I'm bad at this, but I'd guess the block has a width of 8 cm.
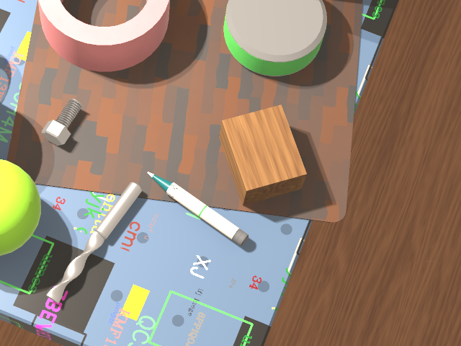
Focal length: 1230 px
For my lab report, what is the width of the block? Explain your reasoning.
Depth: about 99.2 cm
Opposite edges: (229, 166), (295, 143)
Size in pixels = sqrt((295 - 229)^2 + (166 - 143)^2) = 70 px
True size = depth * size in pixels / focal length = 99.2 * 70 / 1230 = 5.6 cm
